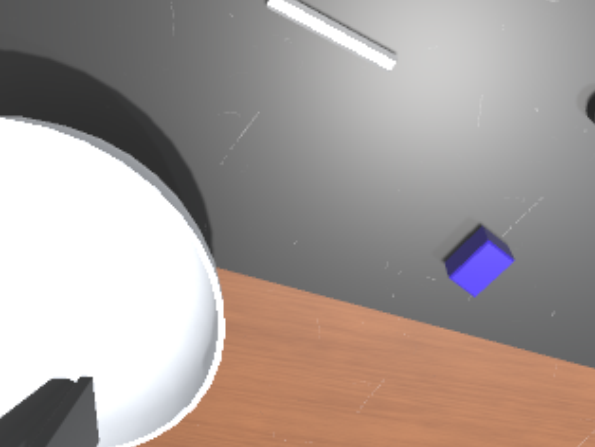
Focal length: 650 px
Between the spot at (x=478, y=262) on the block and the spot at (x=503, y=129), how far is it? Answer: Approx. 7 cm.
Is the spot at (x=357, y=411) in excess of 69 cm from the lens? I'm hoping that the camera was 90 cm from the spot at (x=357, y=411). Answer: Nope.
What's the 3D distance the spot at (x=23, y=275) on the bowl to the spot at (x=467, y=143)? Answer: Approx. 26 cm.
